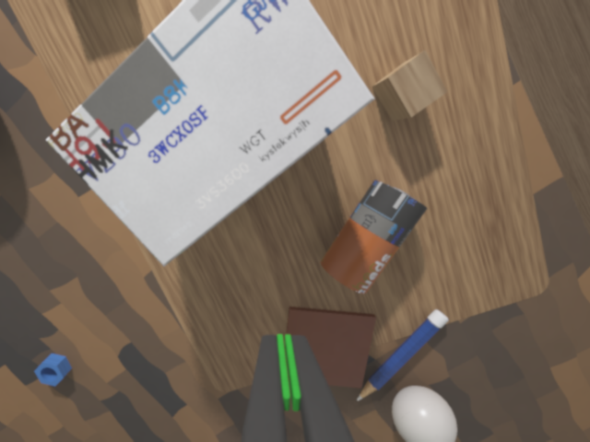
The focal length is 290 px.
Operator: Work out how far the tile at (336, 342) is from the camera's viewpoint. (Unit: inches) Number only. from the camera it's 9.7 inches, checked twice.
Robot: 9.7
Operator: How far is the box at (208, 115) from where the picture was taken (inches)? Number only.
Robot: 3.9
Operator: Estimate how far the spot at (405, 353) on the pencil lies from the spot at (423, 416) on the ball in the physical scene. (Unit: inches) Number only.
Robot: 1.7
